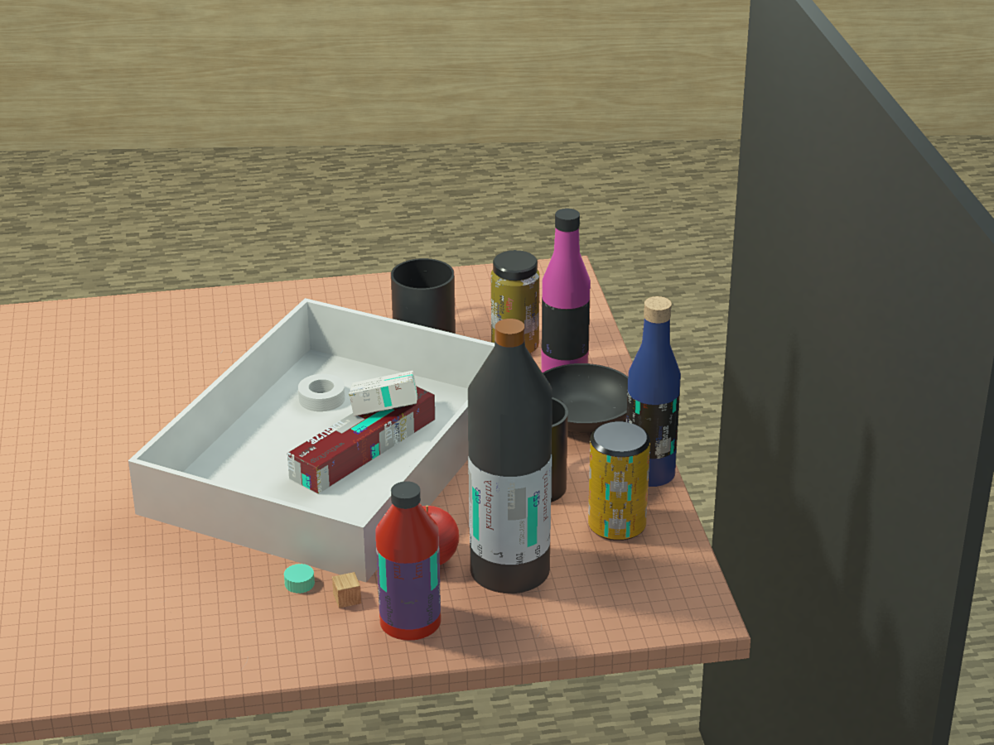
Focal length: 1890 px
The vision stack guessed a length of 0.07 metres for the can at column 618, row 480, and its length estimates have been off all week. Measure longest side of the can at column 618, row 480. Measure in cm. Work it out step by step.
Distance from the camera ~ 210.3 cm
Opposite edges: (617, 540), (620, 422)
Size in pixels = sqrt((620 - 617)**2 + (540 - 422)**2) = 118 px
Physical size = distance from the camera * size in pixels / focal length = 210.3 * 118 / 1890 = 13.1 cm
